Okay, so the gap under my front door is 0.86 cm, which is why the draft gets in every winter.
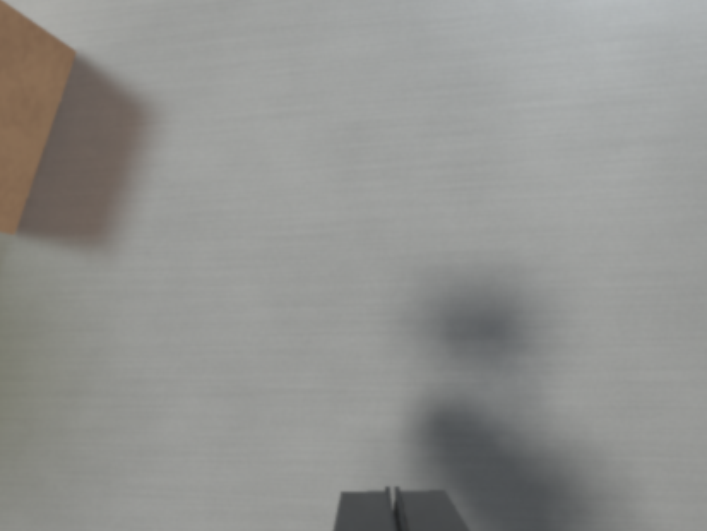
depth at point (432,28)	18 cm.
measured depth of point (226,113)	19 cm.
